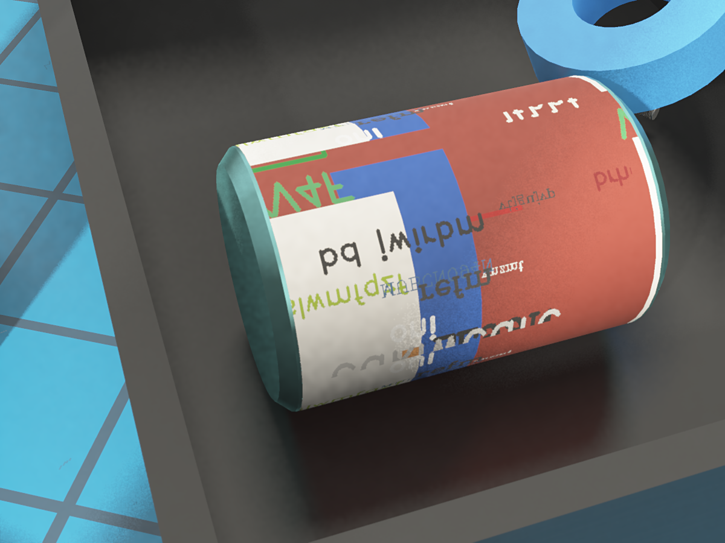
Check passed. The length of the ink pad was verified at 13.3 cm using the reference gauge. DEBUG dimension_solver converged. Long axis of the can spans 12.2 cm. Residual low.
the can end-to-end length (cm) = 12.2
